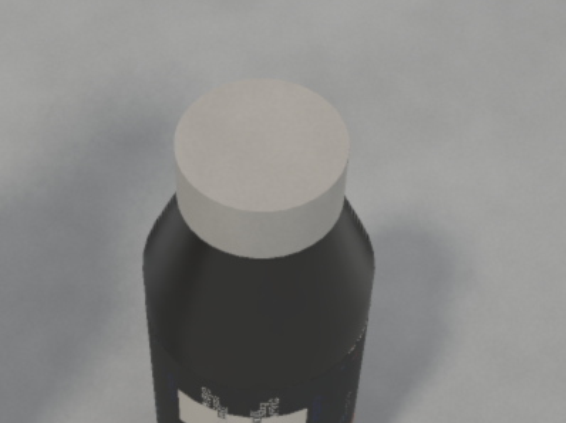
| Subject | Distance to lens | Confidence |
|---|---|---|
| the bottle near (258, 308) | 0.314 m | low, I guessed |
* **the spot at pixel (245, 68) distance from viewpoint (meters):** 0.395
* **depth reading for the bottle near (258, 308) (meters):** 0.237
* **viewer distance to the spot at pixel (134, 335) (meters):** 0.337
